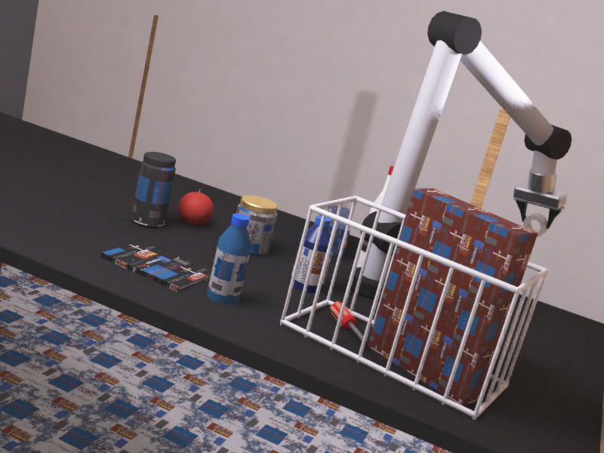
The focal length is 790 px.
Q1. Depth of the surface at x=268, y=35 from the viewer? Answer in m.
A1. 4.472 meters

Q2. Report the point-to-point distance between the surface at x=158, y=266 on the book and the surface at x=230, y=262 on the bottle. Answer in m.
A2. 0.166 meters

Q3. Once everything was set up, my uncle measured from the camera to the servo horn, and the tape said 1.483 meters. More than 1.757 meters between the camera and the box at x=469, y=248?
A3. No

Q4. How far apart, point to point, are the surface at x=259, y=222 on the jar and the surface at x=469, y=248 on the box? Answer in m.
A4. 0.539 meters

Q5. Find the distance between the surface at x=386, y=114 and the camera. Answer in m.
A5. 4.47 meters

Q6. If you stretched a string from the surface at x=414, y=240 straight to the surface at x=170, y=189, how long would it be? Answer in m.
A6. 0.595 meters

